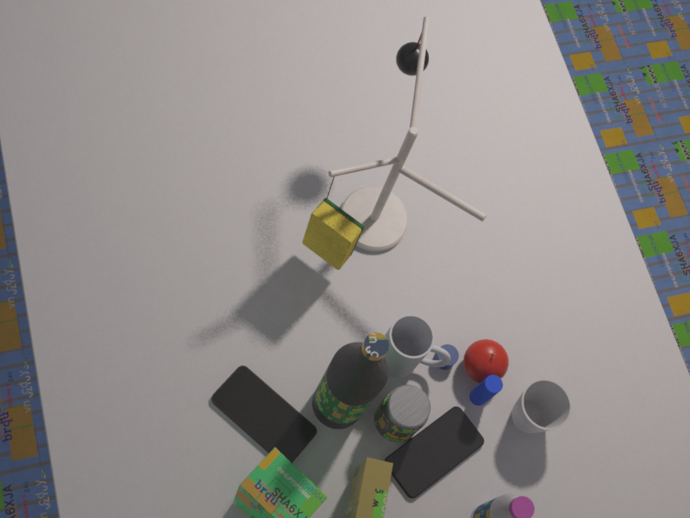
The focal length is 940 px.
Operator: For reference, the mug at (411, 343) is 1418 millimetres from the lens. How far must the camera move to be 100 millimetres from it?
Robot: That would be 1318 millimetres.
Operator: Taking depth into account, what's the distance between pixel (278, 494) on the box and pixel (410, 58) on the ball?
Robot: The vector from pixel (278, 494) on the box to pixel (410, 58) on the ball has a length of 622 millimetres.
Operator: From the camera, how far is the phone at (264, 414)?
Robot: The distance between the lens and the phone at (264, 414) is 1343 millimetres.
